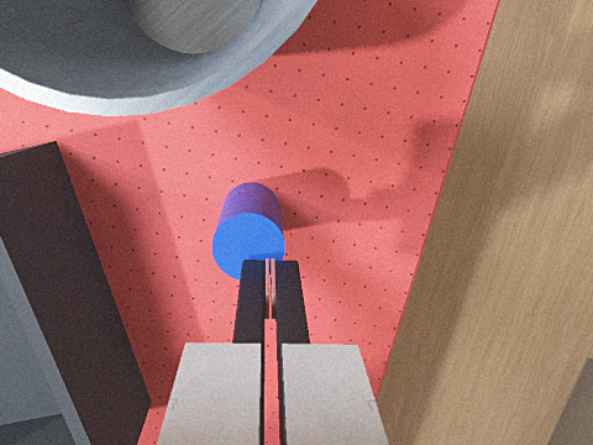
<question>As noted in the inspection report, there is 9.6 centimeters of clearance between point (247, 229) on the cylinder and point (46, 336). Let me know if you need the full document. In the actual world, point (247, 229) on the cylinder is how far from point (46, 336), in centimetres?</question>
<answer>Straight line: 9.6 centimeters.</answer>
